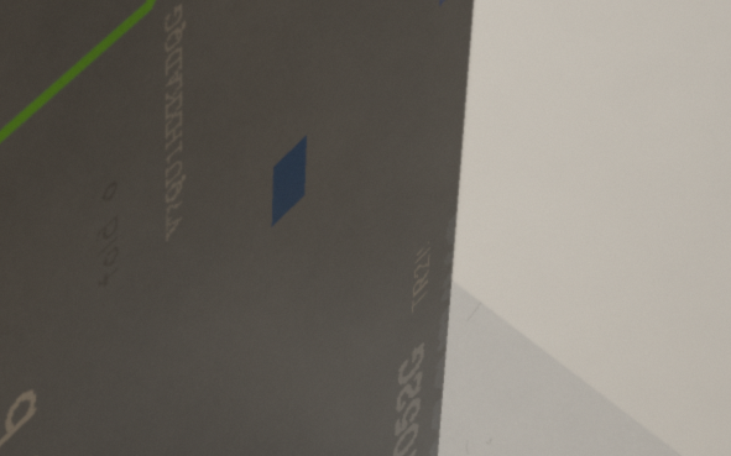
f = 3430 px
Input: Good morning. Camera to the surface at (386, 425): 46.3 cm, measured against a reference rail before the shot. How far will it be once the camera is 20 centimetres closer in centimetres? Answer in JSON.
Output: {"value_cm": 26.3}
